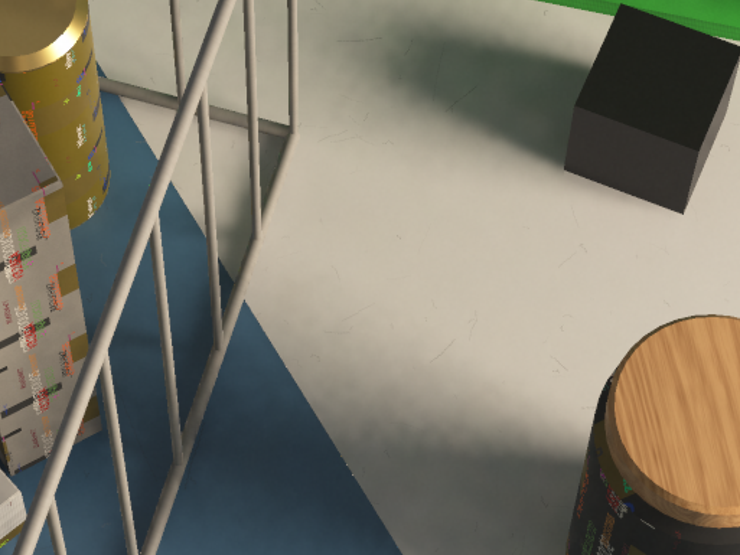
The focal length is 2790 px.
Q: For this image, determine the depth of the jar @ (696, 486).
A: 35.9 inches
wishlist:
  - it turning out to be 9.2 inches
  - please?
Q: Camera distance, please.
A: 35.9 inches
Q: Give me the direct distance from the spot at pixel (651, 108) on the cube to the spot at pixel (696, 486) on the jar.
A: 8.5 inches
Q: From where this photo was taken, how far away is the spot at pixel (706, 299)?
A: 43.4 inches
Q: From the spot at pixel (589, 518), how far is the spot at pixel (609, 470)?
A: 1.8 inches
